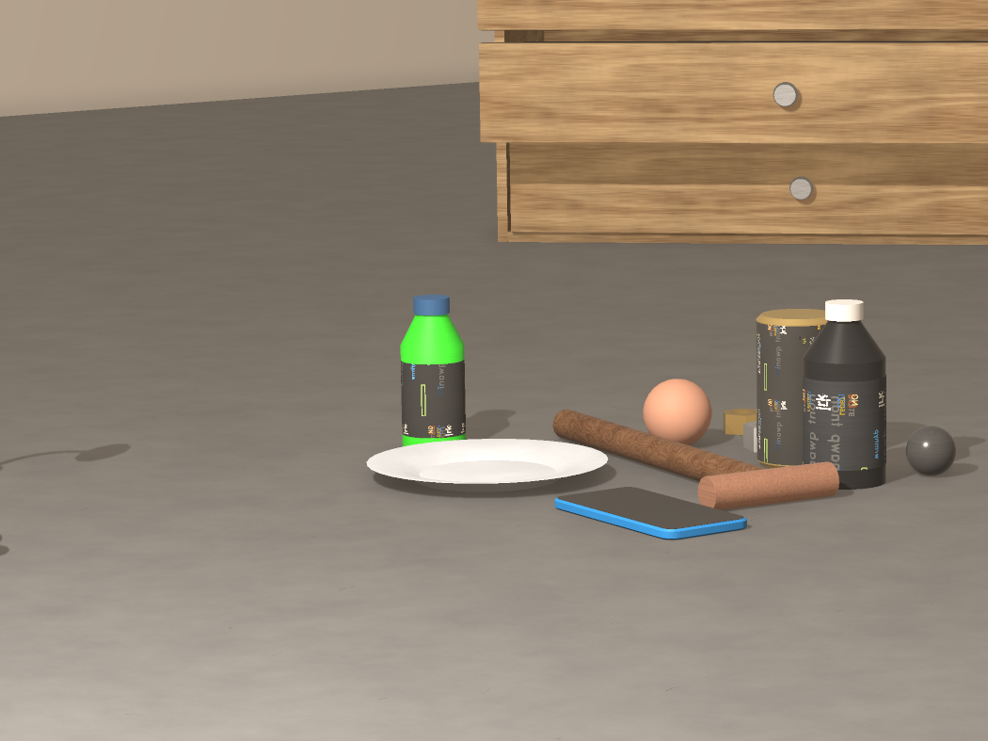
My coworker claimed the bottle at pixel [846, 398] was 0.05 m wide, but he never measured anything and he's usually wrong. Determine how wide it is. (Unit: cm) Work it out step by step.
Distance ≈ 285.0 cm
Edges: (803, 394), (885, 394)
Size in pixels = 885 - 803 = 82 px
Focal length ≈ 3670 px
True size = distance · size in pixels / focal length = 285.0 · 82 / 3670 = 6.4 cm
